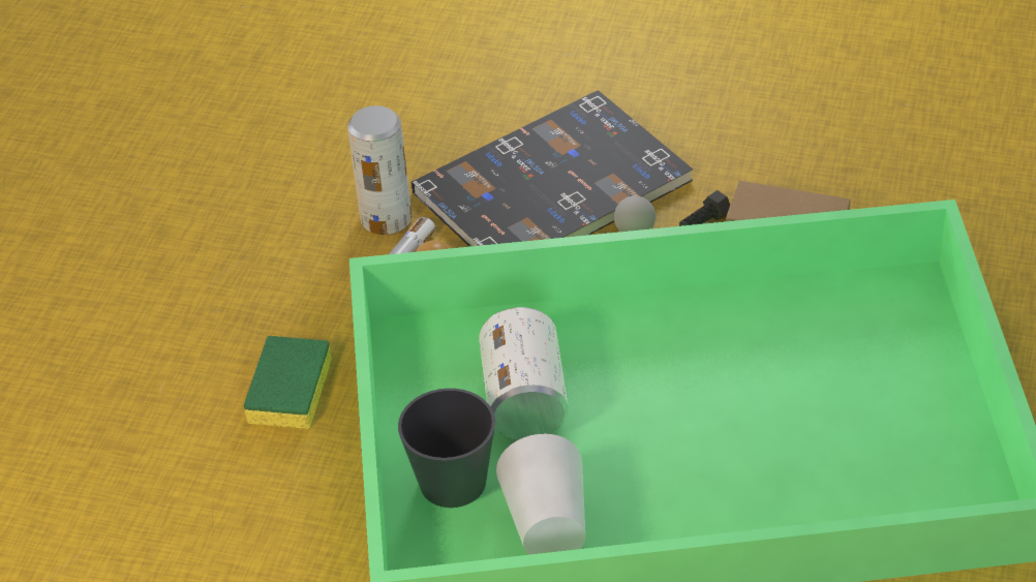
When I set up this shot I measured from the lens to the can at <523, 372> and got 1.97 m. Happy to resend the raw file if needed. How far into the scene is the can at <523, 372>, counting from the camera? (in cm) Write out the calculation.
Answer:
Distance ≈ 197.0 cm, as given
Answer: 197.0 cm
